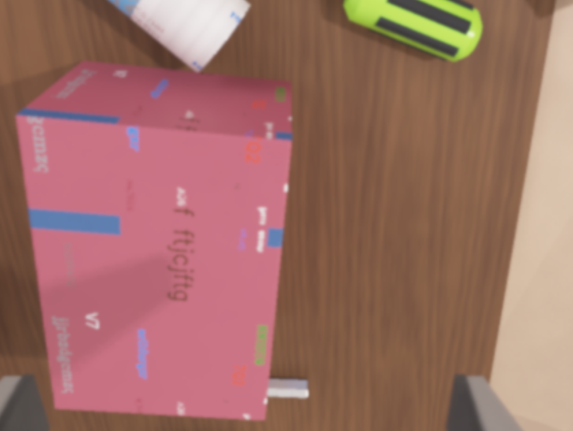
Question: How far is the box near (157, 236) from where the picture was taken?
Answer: 6.8 inches

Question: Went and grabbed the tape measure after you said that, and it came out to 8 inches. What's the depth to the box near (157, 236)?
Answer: 8 inches

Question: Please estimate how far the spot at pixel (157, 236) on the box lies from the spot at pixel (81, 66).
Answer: 3.2 inches

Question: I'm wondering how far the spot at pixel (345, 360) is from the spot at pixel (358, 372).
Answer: 0.4 inches

